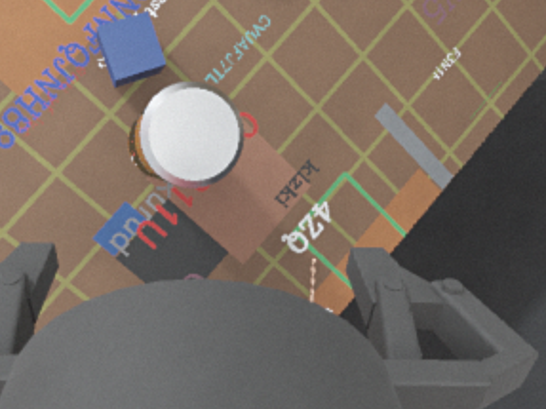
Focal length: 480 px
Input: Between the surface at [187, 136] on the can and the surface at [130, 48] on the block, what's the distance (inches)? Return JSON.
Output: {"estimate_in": 4.7}
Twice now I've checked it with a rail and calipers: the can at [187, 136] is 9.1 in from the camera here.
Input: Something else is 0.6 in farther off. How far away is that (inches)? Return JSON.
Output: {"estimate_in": 9.7}
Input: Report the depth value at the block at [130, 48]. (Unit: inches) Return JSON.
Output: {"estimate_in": 12.2}
